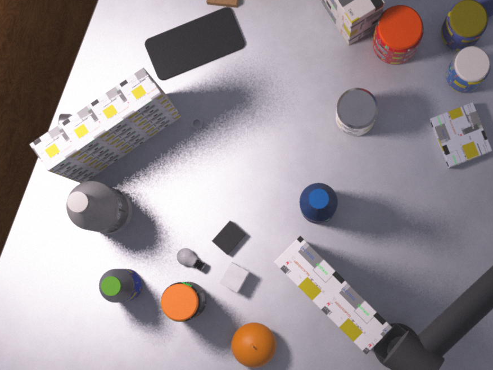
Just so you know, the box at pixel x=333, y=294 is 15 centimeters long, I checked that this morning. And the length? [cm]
15

